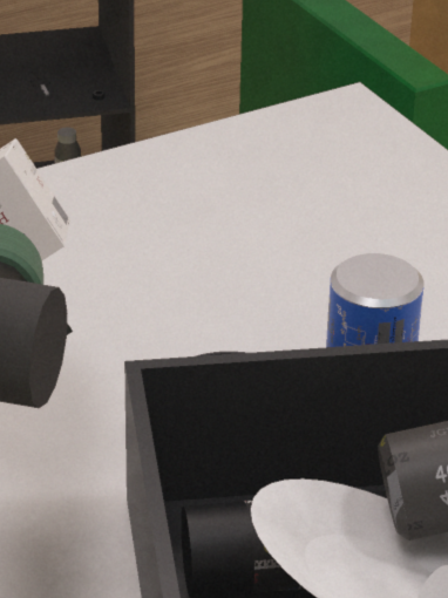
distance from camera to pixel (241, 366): 124 cm
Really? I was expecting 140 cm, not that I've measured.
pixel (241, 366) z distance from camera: 124 cm
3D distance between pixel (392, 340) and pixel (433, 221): 32 cm
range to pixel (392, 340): 132 cm
